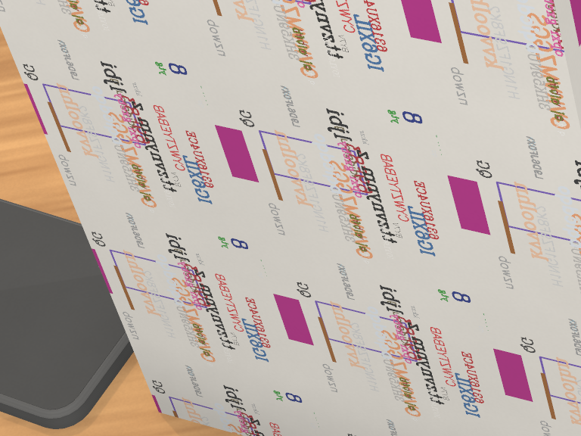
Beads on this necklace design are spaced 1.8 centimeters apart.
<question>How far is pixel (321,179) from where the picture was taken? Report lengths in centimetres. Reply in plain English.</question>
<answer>Close to 65.3 cm.</answer>
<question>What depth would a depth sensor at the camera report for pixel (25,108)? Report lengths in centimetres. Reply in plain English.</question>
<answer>It's about 88.1 cm away.</answer>
